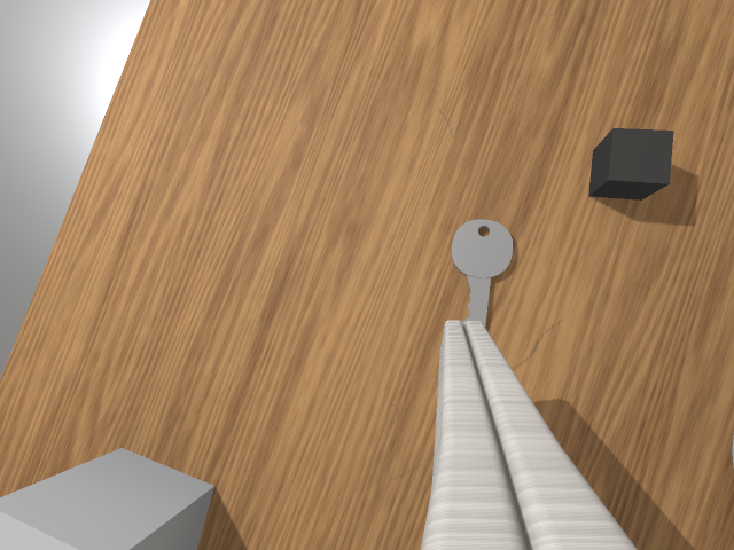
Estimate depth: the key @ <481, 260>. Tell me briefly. Close to 13.8 cm.
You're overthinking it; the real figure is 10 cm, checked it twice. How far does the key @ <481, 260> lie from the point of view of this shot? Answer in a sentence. The camera is 10 cm from the key @ <481, 260>.
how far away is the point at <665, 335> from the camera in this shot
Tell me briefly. 9.2 cm.
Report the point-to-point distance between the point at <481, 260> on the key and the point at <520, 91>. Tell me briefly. 4.7 cm
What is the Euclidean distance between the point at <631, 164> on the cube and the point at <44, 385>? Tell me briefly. 17.5 cm
